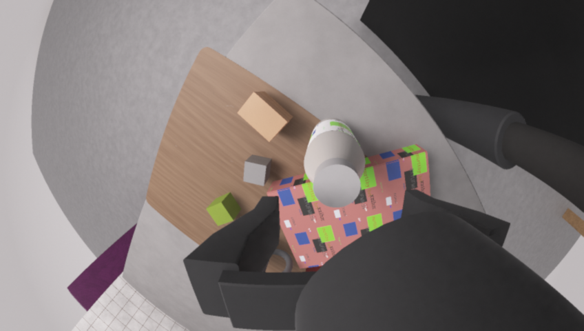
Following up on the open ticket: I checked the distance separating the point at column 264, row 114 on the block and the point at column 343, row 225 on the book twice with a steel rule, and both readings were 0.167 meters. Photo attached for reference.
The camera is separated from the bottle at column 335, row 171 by 0.126 meters.
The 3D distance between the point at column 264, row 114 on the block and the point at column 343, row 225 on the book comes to 0.167 meters.
